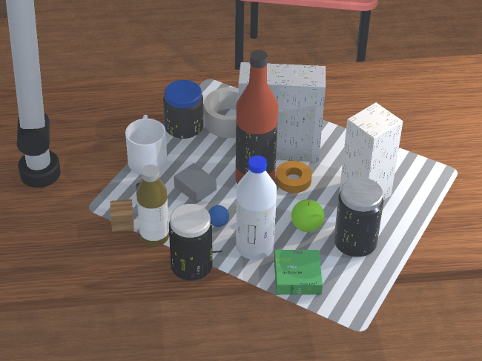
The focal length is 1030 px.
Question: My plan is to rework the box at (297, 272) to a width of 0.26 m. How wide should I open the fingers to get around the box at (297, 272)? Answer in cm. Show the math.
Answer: Depth ≈ 176.9 cm
Endpoints: (275, 272), (320, 272)
Size in pixels = 320 - 275 = 45 px
Physical size = depth * size in pixels / focal length = 176.9 * 45 / 1030 = 7.7 cm
